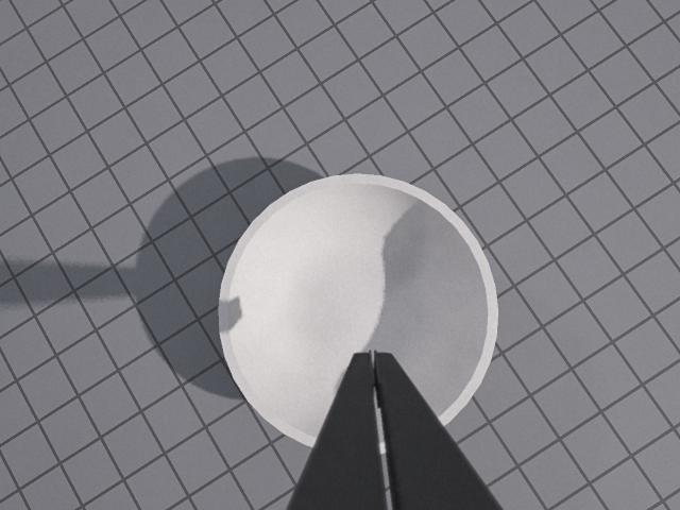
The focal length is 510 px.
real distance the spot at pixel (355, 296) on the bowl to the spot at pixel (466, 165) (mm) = 63
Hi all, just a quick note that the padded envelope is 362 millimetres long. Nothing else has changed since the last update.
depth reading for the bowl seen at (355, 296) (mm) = 178
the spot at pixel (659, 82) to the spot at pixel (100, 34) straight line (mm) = 211
